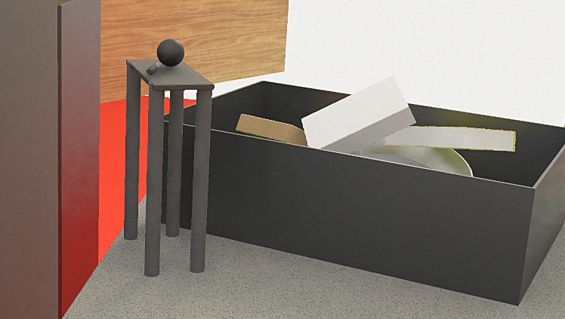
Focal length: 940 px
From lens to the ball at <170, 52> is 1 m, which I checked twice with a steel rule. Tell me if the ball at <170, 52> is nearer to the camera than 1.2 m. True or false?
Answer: True
